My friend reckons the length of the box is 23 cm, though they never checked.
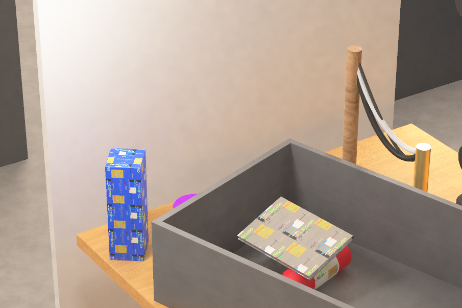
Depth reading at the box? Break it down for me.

Actual size ≈ 21.7 cm
Edge pixels: (125, 148), (128, 260)
Size in the image = sqrt((128 - 125)^2 + (260 - 148)^2) = 112 px
Focal length ≈ 1490 px
Depth = focal length * actual size / size in the image = 1490 * 21.7 / 112 = 288.7 cm
